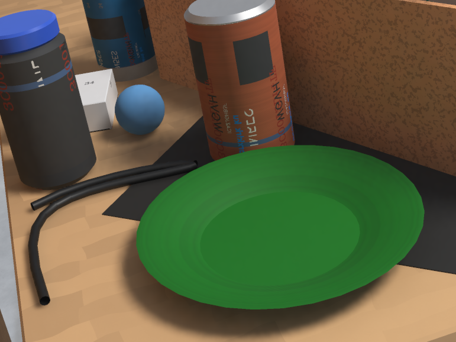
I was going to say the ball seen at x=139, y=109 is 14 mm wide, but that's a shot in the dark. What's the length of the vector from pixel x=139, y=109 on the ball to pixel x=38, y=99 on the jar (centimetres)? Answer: 10.1 cm
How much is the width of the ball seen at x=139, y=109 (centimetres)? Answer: 4.1 cm
